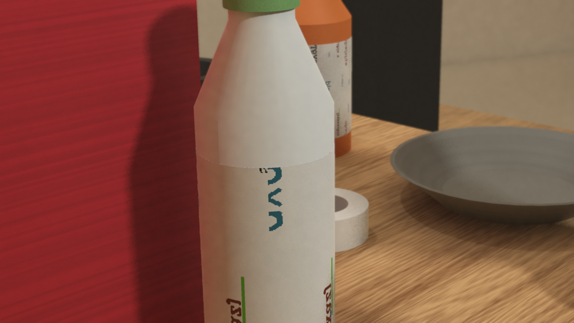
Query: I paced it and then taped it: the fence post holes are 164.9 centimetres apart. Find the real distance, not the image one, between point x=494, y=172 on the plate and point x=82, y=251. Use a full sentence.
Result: Taking depth into account, point x=494, y=172 on the plate and point x=82, y=251 are 34.1 centimetres apart.
